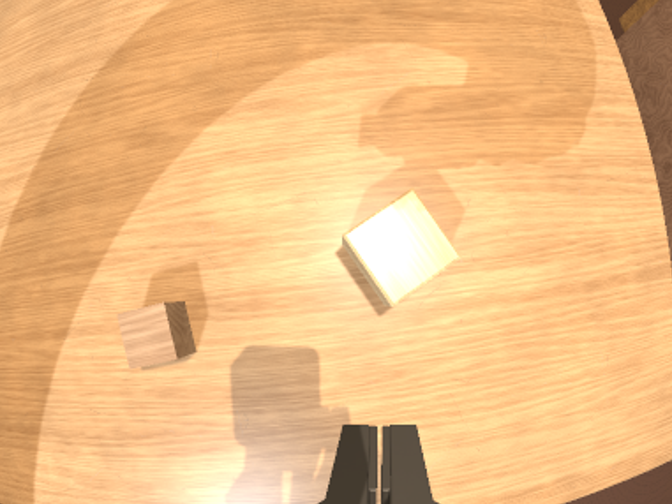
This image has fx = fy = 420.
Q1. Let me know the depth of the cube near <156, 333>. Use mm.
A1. 200 millimetres

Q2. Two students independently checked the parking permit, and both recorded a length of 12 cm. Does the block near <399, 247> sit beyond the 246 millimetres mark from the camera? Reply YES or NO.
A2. NO

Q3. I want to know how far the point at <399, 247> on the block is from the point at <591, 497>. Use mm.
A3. 1449 millimetres

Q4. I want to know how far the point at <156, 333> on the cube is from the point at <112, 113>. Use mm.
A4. 154 millimetres

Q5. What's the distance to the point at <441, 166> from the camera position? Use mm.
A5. 237 millimetres

